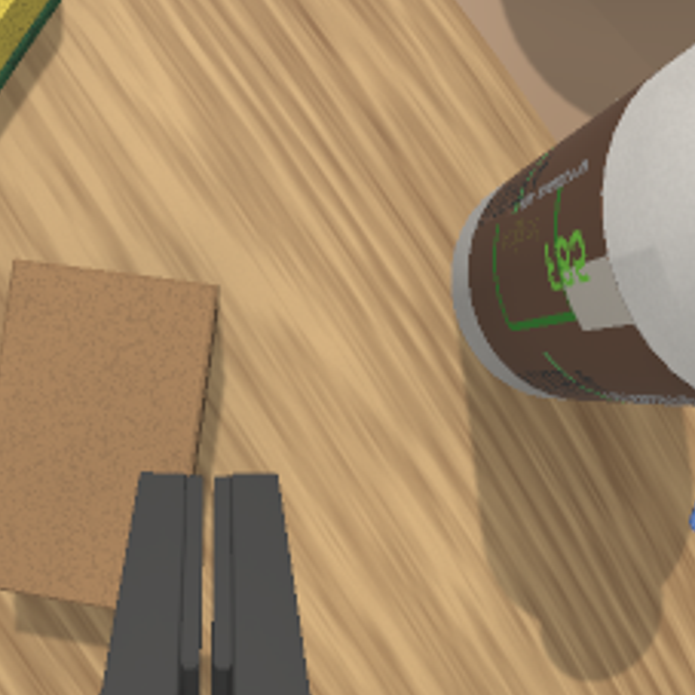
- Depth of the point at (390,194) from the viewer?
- approximately 0.199 m
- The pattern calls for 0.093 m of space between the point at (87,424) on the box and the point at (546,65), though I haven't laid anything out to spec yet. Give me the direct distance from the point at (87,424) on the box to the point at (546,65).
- approximately 0.137 m
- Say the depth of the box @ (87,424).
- approximately 0.154 m
